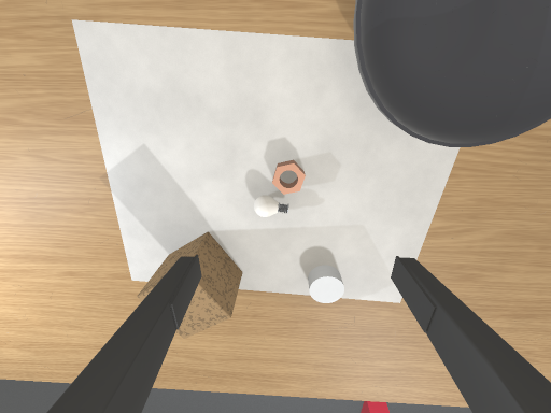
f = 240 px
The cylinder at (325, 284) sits 30.6 cm from the camera.
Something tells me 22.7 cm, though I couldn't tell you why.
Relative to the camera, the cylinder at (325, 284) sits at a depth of 30.6 cm.
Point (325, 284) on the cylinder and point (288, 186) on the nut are 13.9 cm apart.
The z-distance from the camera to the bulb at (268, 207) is 26.4 cm.
